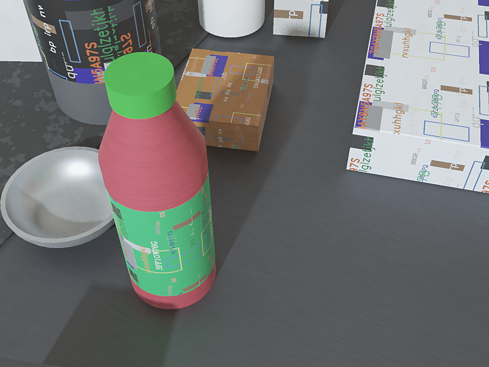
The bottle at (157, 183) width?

0.051 meters

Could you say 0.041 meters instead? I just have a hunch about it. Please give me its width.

0.051 meters

